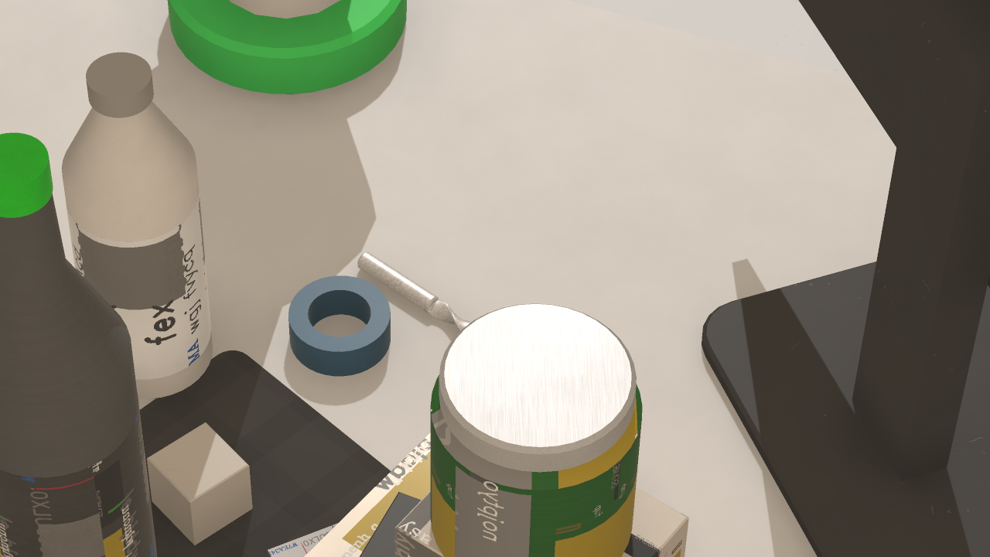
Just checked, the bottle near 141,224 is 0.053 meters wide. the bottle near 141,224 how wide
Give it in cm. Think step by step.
Actual span = 5.3 cm (your figure)
Answer: 5.3 cm
